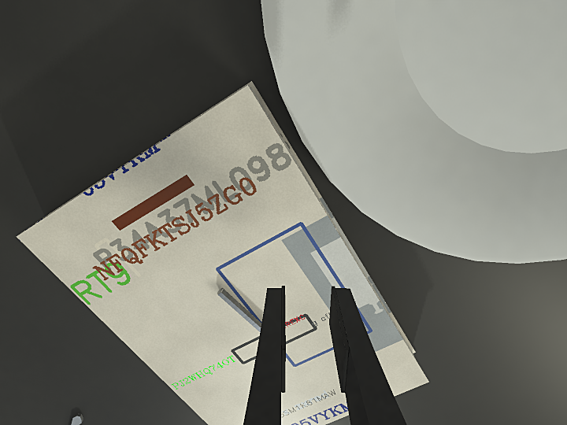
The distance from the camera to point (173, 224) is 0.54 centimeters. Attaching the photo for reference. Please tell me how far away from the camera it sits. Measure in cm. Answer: About 16.2 centimeters, going by the photo. Is 0.54 centimeters a typo?
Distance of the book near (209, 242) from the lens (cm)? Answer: 16.6 centimeters.
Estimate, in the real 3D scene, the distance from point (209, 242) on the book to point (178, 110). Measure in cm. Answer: 6.1 centimeters.
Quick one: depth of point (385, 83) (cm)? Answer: 15.4 centimeters.
